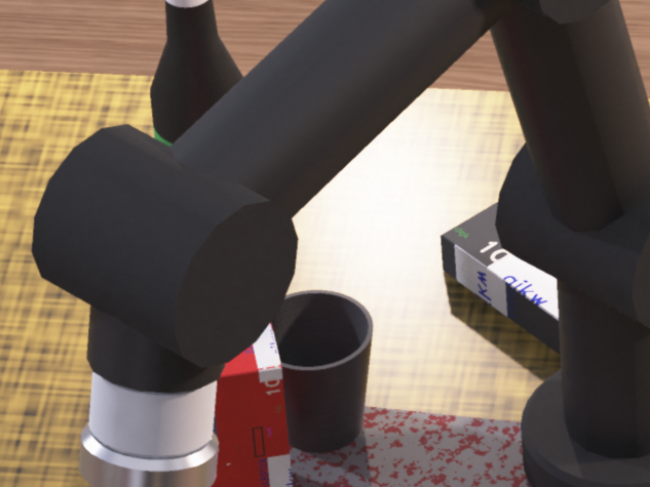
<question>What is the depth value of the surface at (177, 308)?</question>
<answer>3.1 m</answer>
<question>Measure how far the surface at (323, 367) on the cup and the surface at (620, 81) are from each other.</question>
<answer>0.32 m</answer>
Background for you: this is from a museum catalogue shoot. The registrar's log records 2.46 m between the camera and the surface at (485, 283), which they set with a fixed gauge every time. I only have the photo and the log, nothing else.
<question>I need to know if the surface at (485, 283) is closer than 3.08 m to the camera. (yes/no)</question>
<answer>yes</answer>
